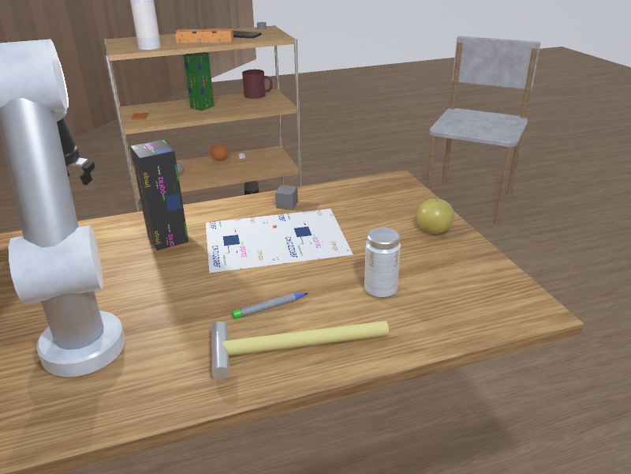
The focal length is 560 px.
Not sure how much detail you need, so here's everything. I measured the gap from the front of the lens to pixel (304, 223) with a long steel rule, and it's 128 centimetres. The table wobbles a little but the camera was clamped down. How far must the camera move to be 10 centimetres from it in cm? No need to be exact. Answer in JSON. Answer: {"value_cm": 118}
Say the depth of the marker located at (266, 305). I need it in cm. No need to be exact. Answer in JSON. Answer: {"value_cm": 100}
